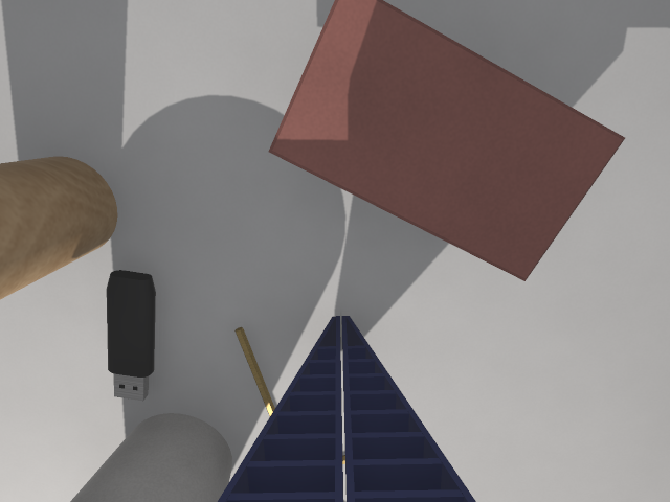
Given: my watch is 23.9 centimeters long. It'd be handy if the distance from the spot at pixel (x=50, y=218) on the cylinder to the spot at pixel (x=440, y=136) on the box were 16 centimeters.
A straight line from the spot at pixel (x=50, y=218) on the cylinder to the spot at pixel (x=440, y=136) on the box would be 10.6 centimeters long.
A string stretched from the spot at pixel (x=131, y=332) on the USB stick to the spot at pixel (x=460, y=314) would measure 12.4 centimeters.
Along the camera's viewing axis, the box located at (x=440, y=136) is 8.9 centimeters out.
